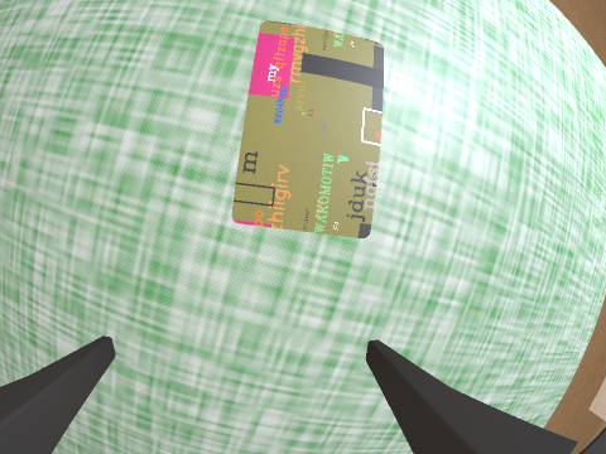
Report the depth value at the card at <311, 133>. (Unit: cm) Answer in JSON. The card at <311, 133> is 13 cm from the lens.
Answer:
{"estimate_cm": 13}
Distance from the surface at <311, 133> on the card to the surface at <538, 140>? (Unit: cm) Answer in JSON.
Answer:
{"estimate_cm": 17.4}
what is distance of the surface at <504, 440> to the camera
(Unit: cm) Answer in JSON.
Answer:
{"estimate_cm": 4.9}
